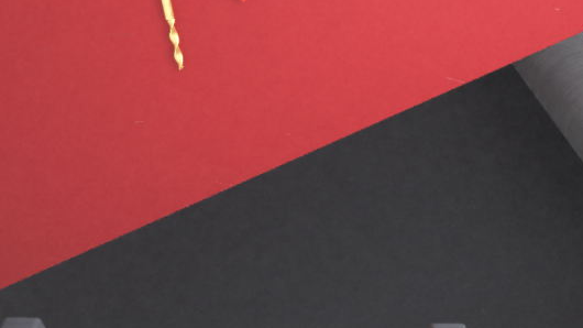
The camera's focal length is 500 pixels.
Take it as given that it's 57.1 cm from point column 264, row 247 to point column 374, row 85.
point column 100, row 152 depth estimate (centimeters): 55.2
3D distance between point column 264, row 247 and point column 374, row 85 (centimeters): 57.1
